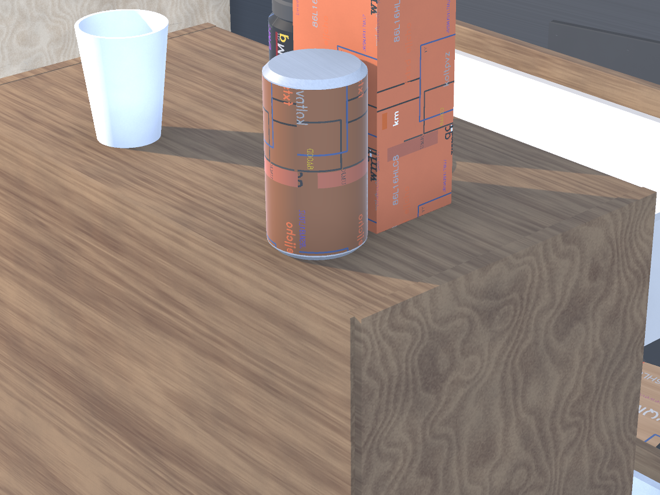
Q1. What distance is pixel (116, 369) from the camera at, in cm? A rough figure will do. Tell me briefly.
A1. Approximately 124cm.

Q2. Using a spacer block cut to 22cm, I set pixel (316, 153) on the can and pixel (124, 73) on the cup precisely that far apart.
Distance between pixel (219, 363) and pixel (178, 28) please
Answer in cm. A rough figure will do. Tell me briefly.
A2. 147cm

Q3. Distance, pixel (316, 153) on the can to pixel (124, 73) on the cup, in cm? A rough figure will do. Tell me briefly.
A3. It comes to 22cm.

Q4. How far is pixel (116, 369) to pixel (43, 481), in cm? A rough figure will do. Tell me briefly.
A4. I get 19cm.

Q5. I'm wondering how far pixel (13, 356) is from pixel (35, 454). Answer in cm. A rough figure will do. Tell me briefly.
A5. It comes to 8cm.

